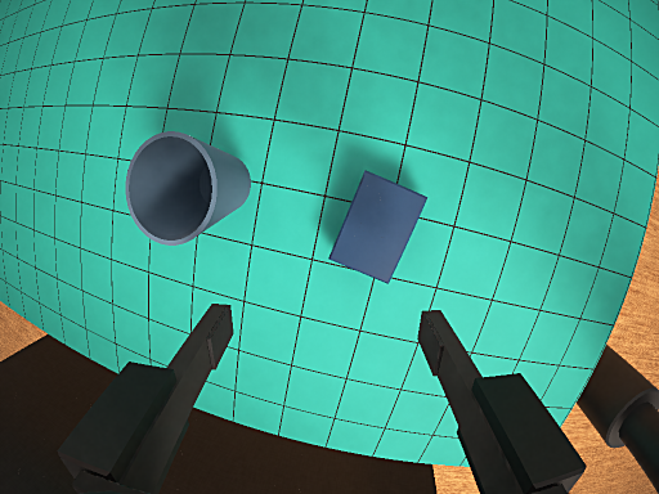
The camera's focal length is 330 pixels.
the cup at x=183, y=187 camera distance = 23cm.
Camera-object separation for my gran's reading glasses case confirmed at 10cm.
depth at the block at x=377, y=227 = 21cm.
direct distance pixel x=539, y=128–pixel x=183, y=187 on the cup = 28cm.
